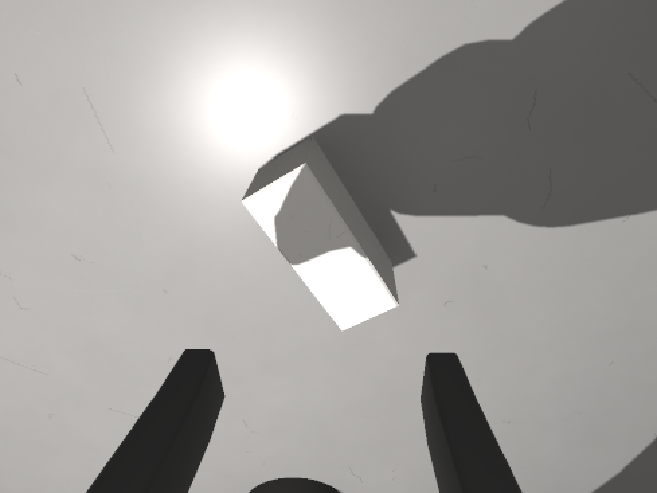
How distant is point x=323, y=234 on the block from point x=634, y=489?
~0.365 m.
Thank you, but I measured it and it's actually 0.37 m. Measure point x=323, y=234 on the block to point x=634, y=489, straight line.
0.37 m.
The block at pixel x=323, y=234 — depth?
~0.179 m.
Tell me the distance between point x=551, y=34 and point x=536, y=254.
~0.108 m.
